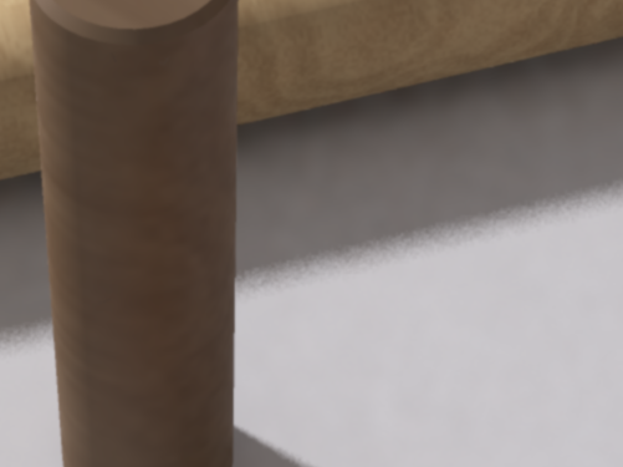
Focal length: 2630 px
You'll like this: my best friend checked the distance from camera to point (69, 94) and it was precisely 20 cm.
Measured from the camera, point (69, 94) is 20 cm away.
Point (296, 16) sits 26 cm from the camera.
